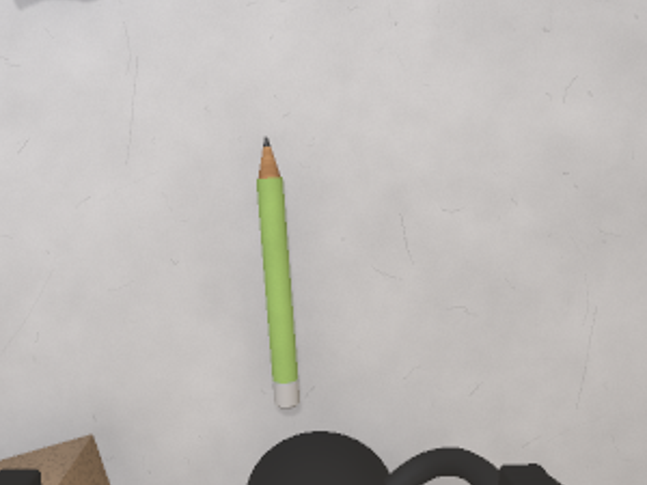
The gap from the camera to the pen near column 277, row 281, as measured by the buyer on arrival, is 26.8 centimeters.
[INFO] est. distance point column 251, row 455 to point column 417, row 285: 11.6 centimeters
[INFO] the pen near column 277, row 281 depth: 26.8 centimeters
